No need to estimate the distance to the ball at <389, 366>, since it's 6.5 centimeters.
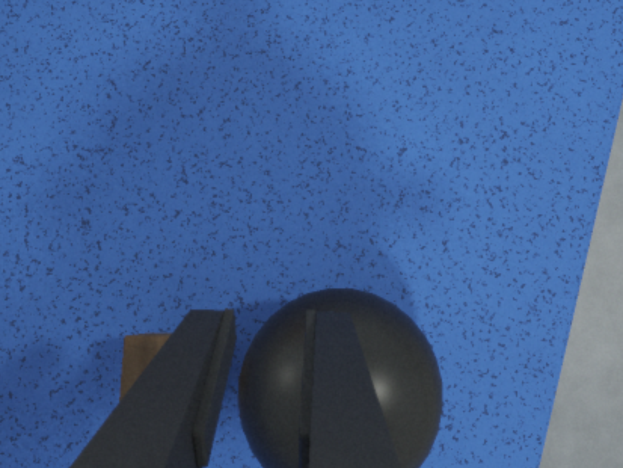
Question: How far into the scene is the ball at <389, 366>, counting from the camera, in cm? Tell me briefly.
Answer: The camera depth at the ball at <389, 366> is 6.5 centimeters.

